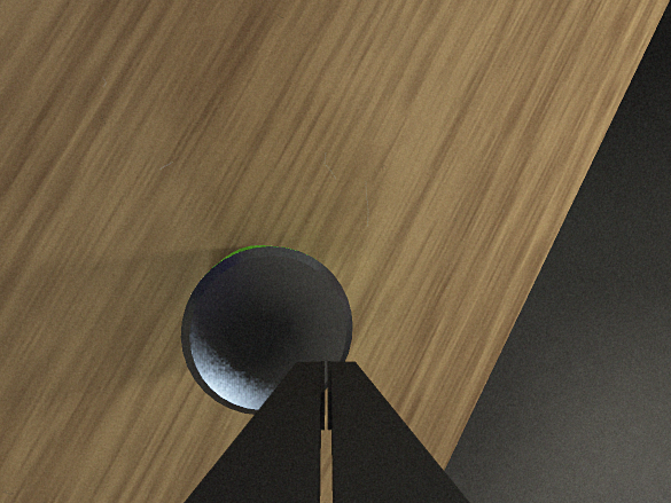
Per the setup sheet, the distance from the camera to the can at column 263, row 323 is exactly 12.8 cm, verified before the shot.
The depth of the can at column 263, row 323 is 12.8 cm.
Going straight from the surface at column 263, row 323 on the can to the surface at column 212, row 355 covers 1.9 cm.
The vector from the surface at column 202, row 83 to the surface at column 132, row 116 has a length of 4 cm.
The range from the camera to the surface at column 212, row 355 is 12.4 cm.
